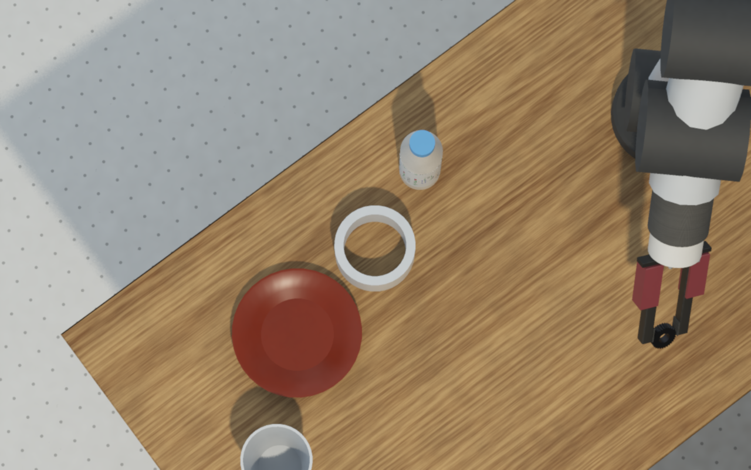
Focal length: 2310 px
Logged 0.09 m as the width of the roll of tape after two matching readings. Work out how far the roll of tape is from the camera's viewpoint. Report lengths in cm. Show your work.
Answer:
Real span = 9.0 cm (from the question)
Endpoints: (334, 248), (415, 248)
Span in pixels = 415 − 334 = 81 px
Distance from the camera = focal length × real span ÷ span in pixels = 2310 × 9.0 ÷ 81 = 256.7 cm
